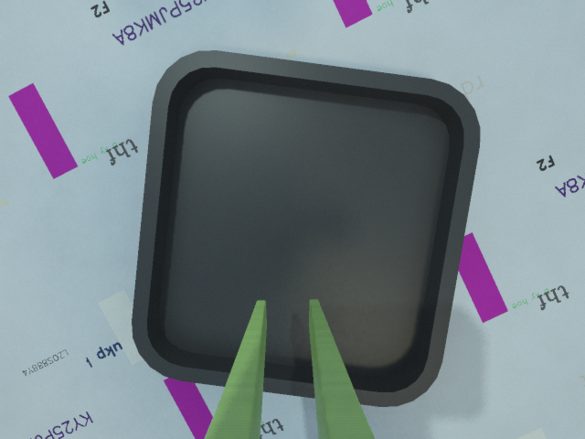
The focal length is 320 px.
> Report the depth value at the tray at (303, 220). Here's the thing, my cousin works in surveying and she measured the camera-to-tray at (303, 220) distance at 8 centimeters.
8 centimeters.
